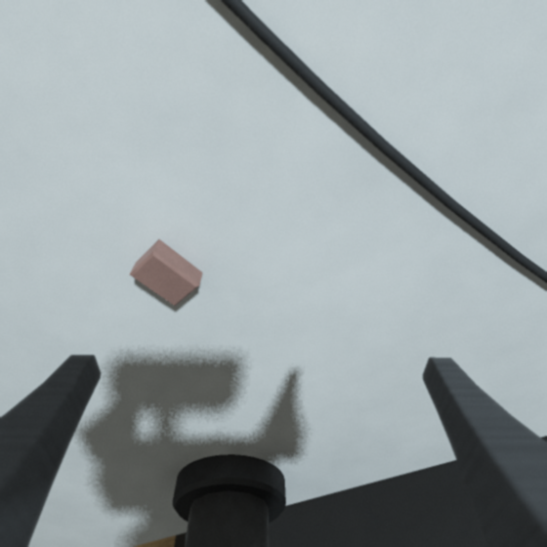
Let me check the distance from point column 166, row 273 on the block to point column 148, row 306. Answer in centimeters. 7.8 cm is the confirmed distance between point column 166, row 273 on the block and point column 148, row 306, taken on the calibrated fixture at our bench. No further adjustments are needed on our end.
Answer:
7.8 cm
